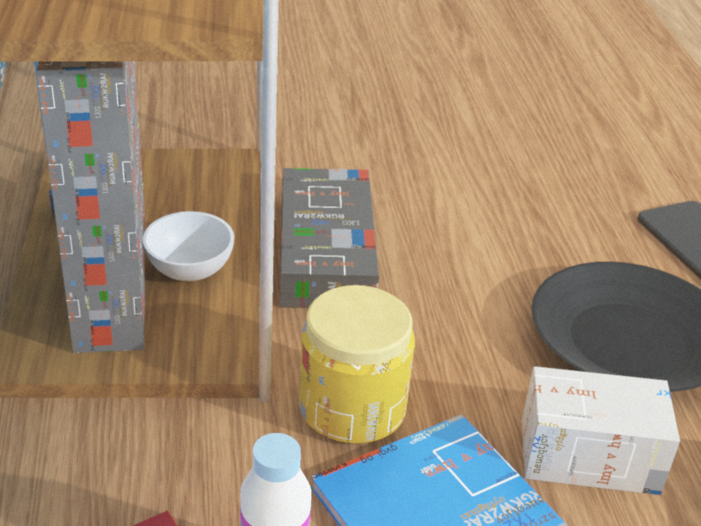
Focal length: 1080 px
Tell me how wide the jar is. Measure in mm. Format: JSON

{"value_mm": 84}

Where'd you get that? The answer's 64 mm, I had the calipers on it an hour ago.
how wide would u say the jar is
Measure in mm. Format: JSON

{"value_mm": 64}

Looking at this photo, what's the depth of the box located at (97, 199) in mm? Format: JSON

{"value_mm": 630}

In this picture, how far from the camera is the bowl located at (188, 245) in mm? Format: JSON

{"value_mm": 785}

